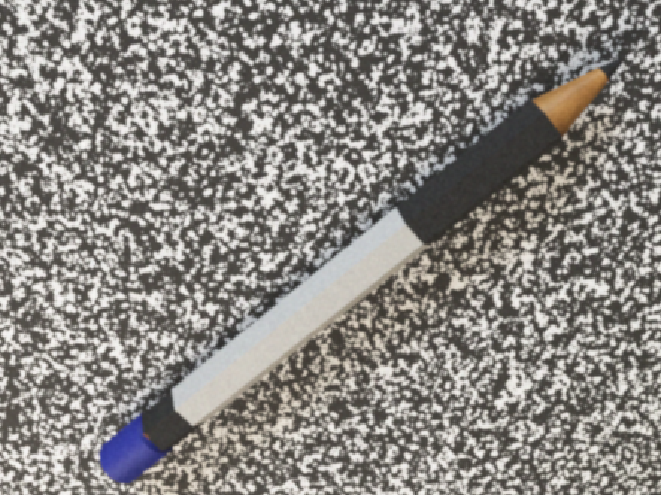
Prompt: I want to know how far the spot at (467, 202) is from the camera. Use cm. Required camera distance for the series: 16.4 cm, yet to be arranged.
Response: ~12.9 cm

